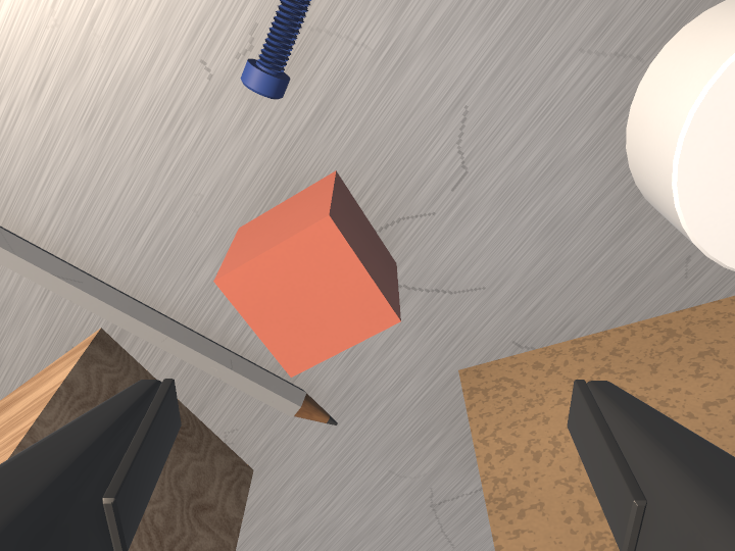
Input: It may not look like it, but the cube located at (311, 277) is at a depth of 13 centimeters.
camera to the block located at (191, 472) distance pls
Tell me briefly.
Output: That's 17 centimeters.
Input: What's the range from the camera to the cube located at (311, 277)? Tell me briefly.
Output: That's 13 centimeters.
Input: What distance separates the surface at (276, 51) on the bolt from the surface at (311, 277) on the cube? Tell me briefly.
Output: It comes to 5 centimeters.
